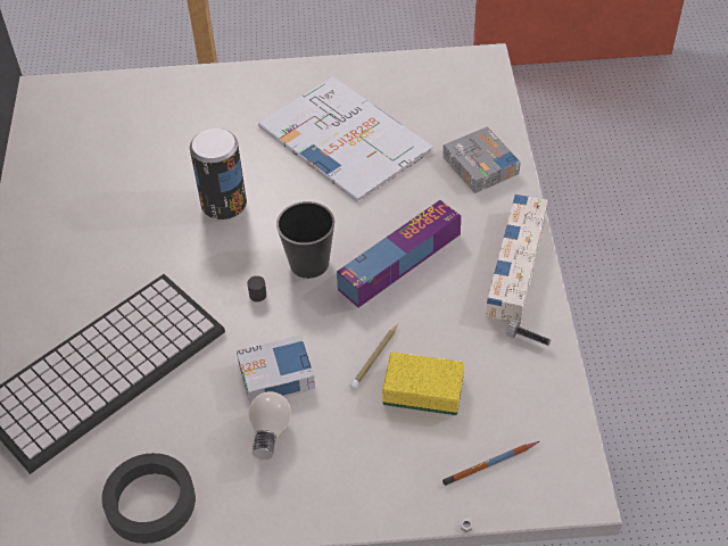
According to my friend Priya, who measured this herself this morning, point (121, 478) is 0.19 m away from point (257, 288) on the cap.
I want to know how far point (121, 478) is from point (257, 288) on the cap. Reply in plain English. Straight line: 0.19 m.
